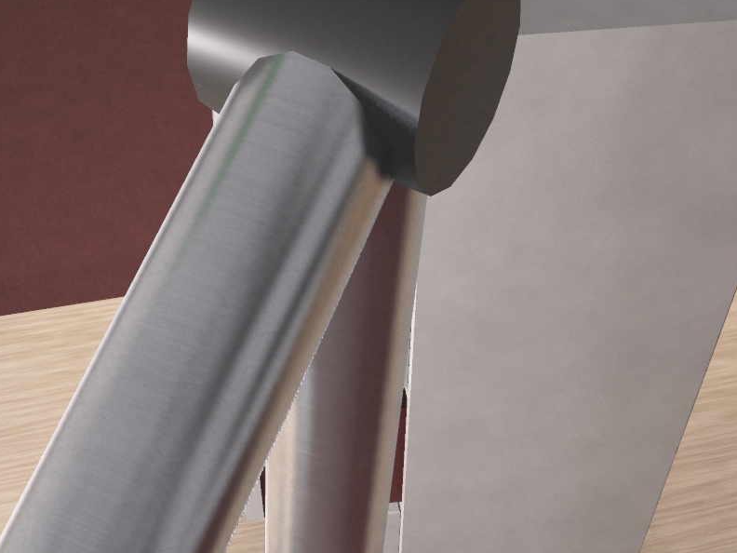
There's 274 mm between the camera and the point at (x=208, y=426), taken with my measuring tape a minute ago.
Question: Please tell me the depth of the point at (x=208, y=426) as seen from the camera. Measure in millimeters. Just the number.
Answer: 274

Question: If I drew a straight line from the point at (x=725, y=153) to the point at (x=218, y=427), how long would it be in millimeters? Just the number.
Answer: 348

